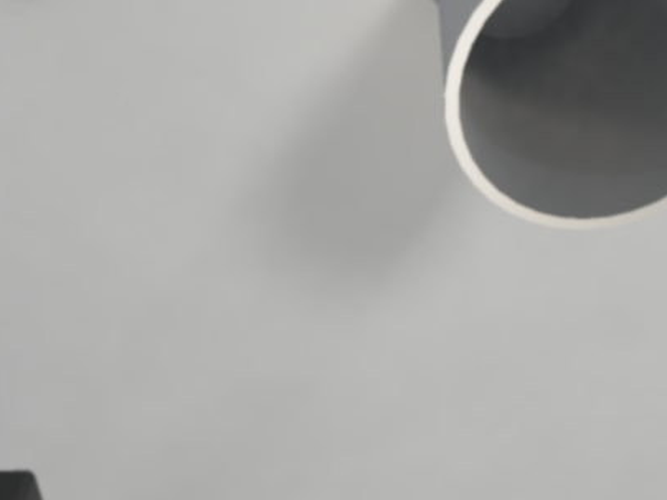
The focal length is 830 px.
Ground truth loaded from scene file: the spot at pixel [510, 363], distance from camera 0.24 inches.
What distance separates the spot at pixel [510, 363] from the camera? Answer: That 0.24 inches doesn't fit this picture. I'd estimate 15.3 inches.
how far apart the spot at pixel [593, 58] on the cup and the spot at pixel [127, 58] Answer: 6.5 inches
